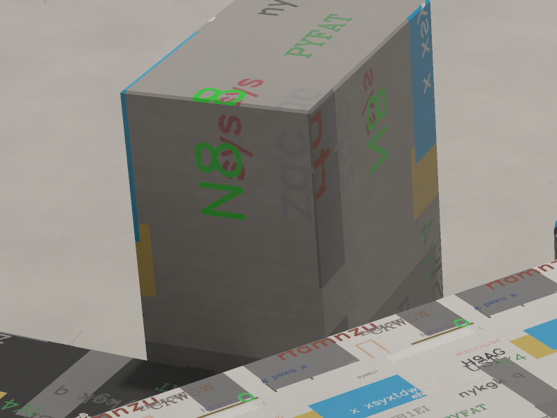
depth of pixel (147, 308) Approx. 817mm.
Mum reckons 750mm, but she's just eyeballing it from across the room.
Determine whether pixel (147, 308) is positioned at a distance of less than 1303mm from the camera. Yep.
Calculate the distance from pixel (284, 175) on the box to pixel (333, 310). Approx. 49mm.
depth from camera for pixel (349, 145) Approx. 792mm.
